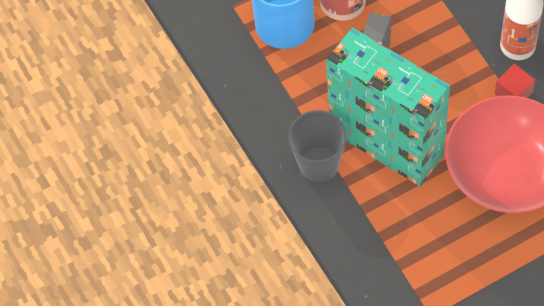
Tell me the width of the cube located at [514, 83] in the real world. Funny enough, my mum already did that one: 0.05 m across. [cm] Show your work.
Physical span = 5.0 cm (given)
There's nothing to calculate: the width is 5.0 cm.
